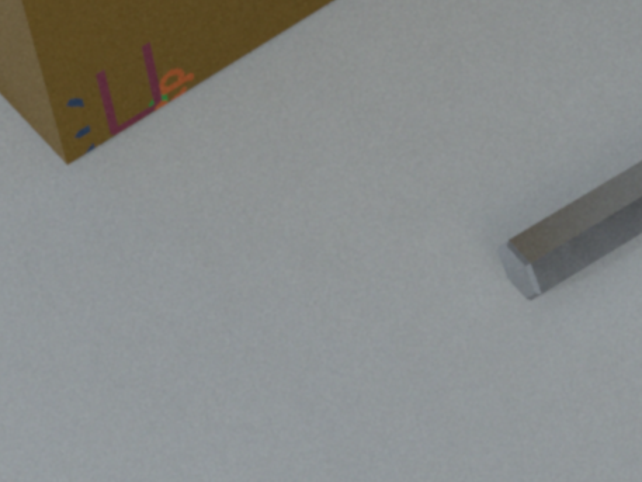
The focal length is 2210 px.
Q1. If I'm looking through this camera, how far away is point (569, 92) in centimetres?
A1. 31.2 centimetres

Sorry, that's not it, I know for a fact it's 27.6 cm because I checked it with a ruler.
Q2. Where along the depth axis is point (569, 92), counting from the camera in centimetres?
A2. 27.6 centimetres

